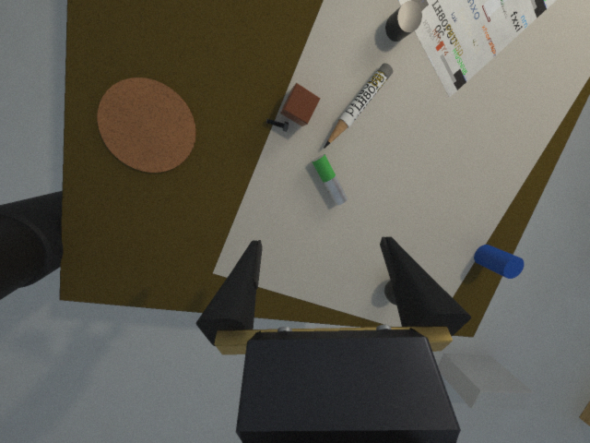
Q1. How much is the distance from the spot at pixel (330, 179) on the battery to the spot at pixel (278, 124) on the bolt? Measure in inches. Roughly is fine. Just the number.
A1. 4

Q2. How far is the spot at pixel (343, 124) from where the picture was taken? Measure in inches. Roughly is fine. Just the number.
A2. 12

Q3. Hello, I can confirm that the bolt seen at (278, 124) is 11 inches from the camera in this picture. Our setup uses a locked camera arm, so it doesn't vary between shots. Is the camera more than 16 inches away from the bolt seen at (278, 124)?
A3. no

